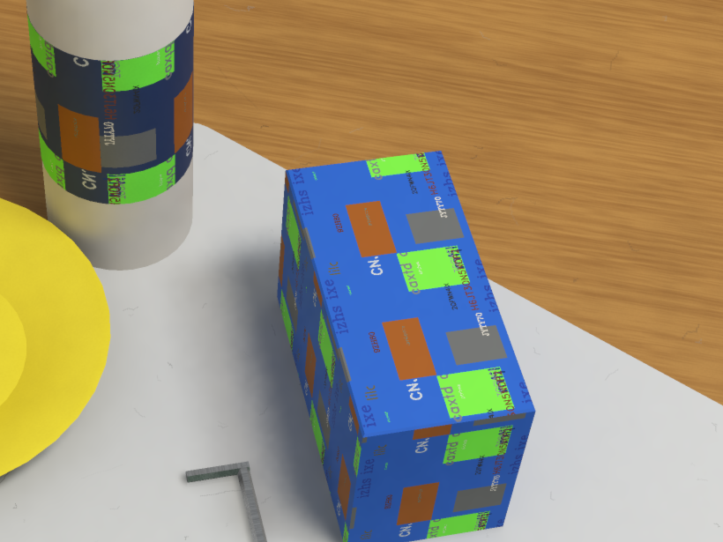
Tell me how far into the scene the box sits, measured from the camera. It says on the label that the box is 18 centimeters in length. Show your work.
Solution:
Actual span = 18.0 cm, as given
Opposite edges: (354, 162), (454, 533)
Apparent span = √((454 - 354)² + (533 - 162)²) = 384 px
Focal length ≈ 1720 px
Distance = focal length · actual span / apparent span = 1720 · 18.0 / 384 = 80.6 cm
